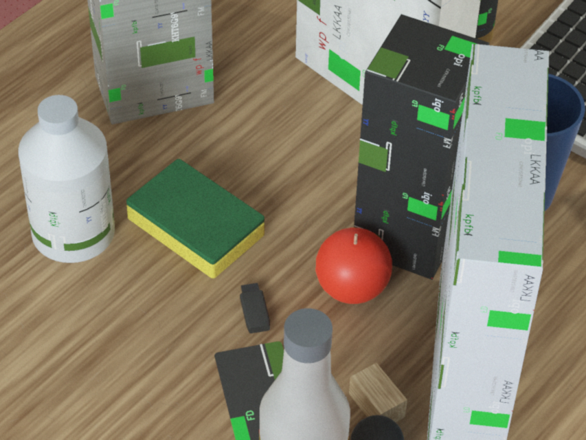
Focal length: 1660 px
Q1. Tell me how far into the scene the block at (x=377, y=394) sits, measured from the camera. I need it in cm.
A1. approximately 124.3 centimeters

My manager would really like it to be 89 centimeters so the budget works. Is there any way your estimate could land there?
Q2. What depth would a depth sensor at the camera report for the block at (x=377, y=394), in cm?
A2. approximately 124.3 centimeters

